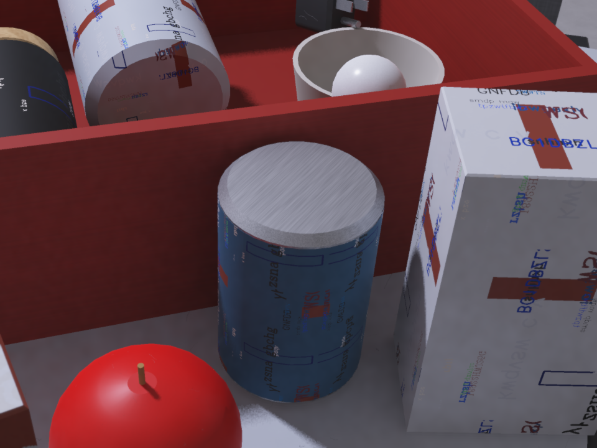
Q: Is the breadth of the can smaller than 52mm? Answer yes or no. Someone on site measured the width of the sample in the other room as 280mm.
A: no
